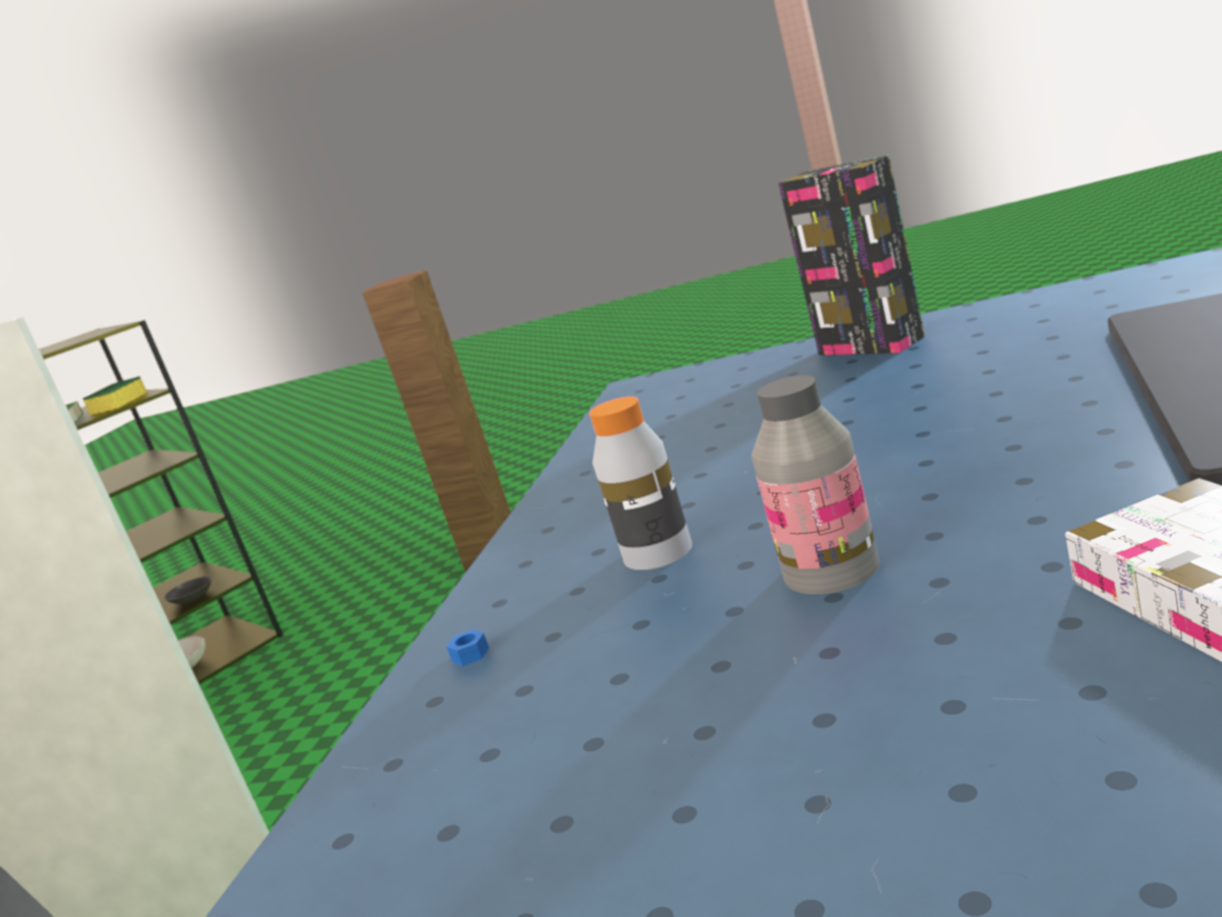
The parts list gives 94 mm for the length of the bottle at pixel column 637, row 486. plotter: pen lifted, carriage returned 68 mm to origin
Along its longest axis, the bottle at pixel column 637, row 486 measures 94 mm.
